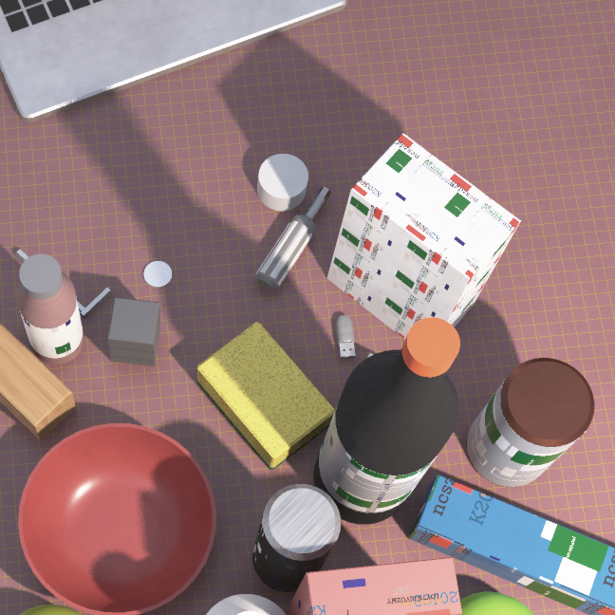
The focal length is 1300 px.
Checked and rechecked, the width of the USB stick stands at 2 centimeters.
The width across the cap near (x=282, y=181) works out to 4.1 centimeters.
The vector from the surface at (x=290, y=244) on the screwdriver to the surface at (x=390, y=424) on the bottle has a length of 29.1 centimeters.
